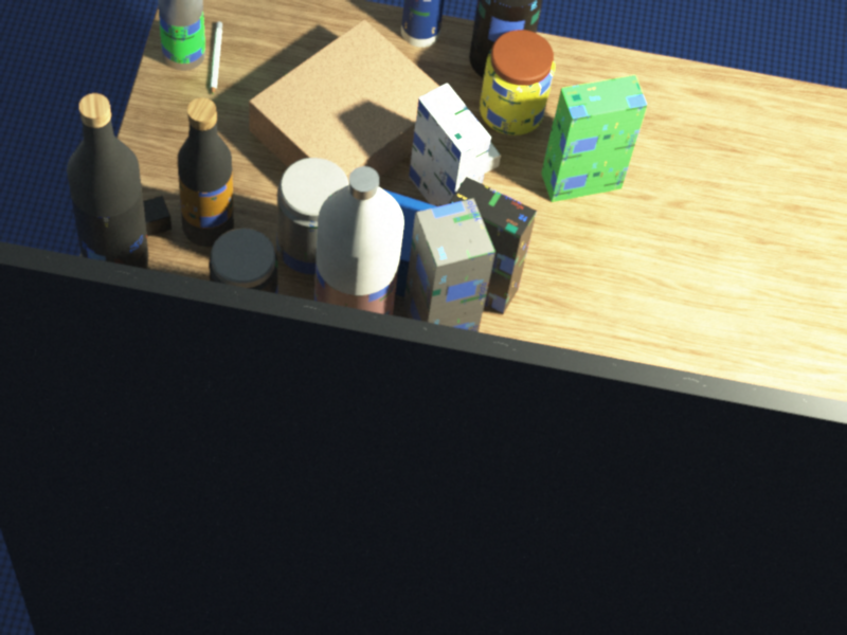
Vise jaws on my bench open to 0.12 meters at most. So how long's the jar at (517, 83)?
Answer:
0.13 meters
